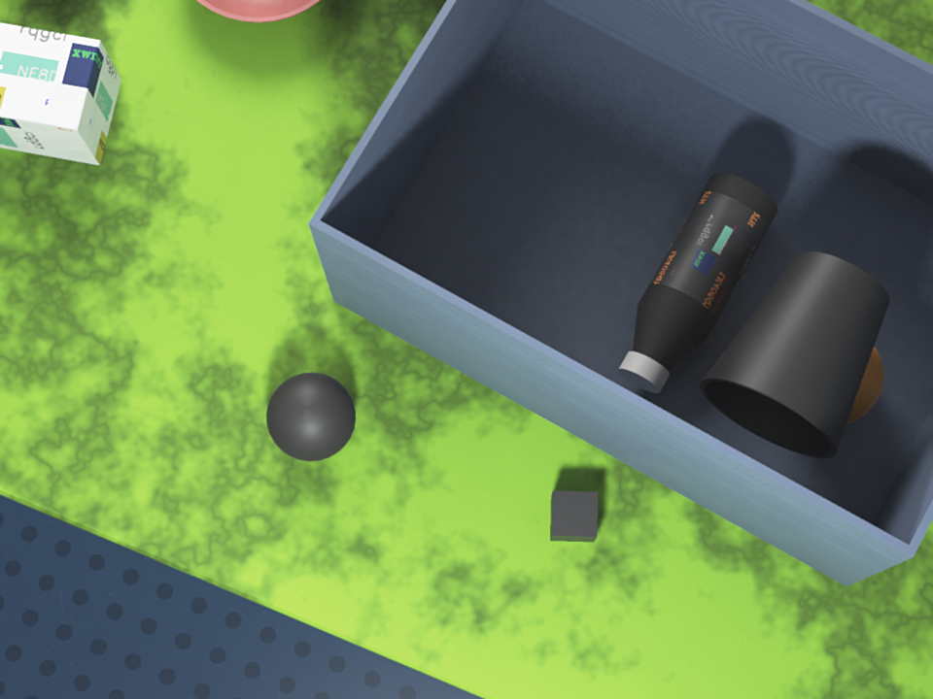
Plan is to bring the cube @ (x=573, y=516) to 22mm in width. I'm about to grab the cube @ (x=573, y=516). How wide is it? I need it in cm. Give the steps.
Depth ≈ 105.4 cm
Opposite edges: (550, 515), (597, 517)
Size in the image = √((597 - 550)² + (517 - 515)²) = 47 px
Focal length ≈ 1680 px
Physical size = depth · size in the image / focal length = 105.4 · 47 / 1680 = 2.9 cm
